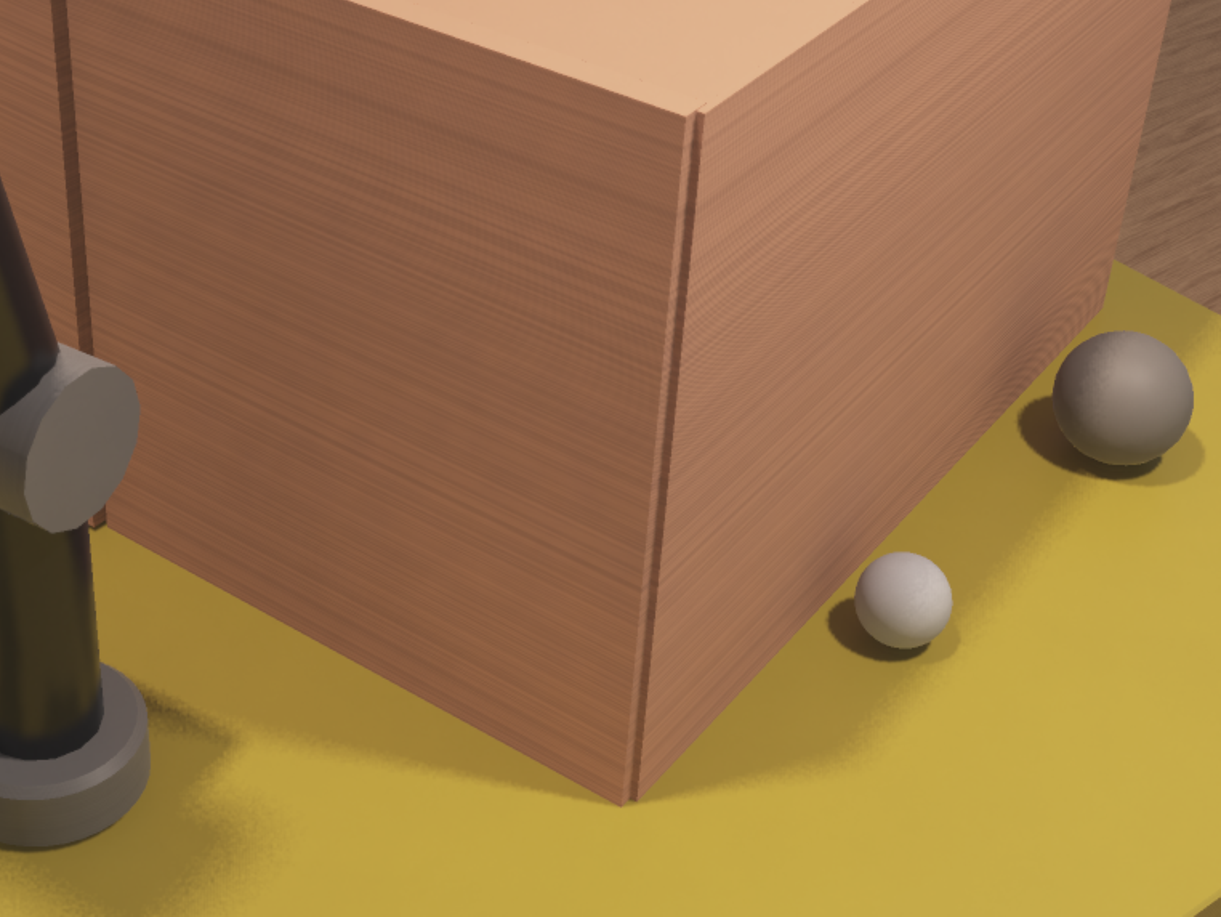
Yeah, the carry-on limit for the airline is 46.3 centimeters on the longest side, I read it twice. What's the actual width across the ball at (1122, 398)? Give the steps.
Depth ≈ 111.5 cm
Edges: (1053, 397), (1192, 397)
Size in the image = 1192 - 1053 = 139 px
Focal length ≈ 2160 px
Actual size = depth * size in the image / focal length = 111.5 * 139 / 2160 = 7.2 cm
